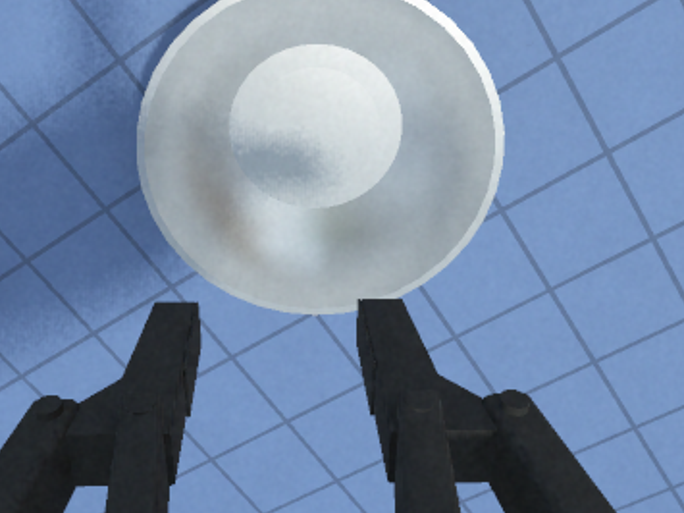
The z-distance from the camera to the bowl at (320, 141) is 26.9 centimetres.
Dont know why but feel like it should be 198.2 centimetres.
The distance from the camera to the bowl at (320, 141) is 26.9 centimetres.
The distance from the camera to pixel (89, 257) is 29.3 centimetres.
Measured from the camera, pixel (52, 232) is 28.6 centimetres away.
